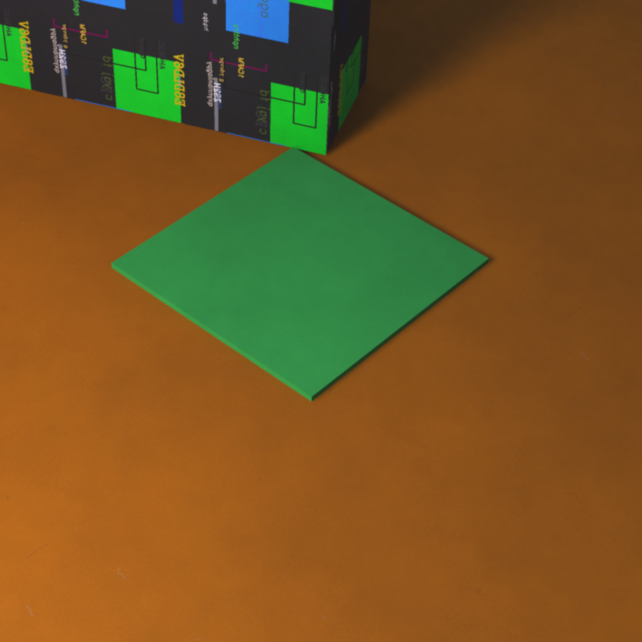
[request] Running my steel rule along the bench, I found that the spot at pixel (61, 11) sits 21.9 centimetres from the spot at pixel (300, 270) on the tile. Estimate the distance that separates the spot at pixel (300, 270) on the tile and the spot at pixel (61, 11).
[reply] According to the information above, 21.9 centimetres.
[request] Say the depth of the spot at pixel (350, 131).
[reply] It's 93 centimetres away.
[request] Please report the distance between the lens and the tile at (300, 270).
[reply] It's 83.1 centimetres away.
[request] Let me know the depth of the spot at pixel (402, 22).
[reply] The camera is 102 centimetres from the spot at pixel (402, 22).
